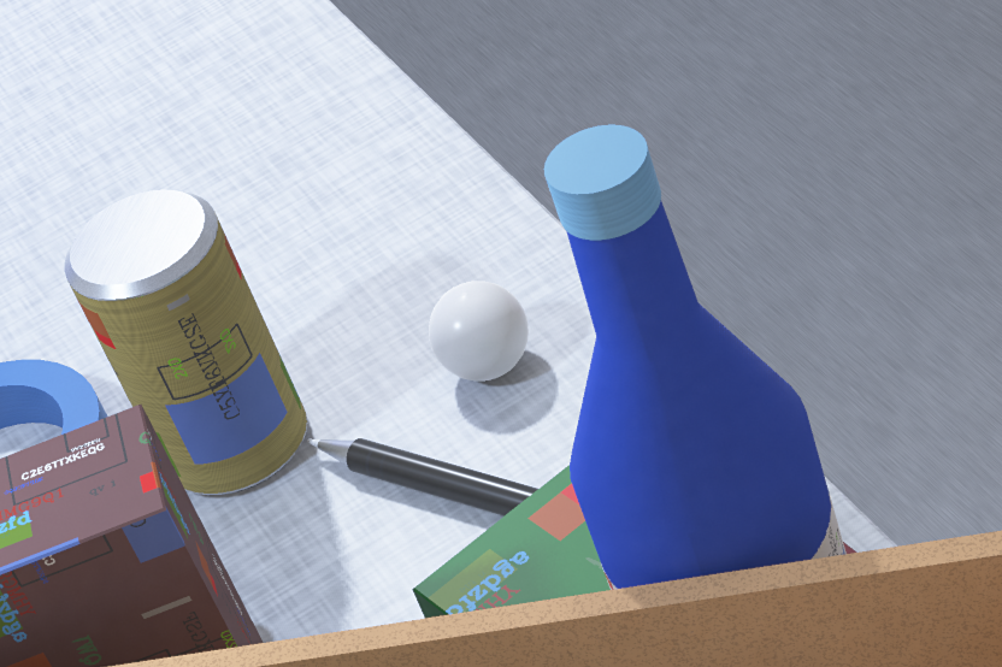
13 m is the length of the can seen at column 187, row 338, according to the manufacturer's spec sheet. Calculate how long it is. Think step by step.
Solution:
13 m can't be right, so I'll go by the picture.
Depth ≈ 115.0 cm
Edges: (119, 202), (259, 483)
Apparent size = √((259 − 119)² + (483 − 202)²) = 314 px
Focal length ≈ 2750 px
True size = depth × apparent size / focal length = 115.0 × 314 / 2750 = 13.1 cm
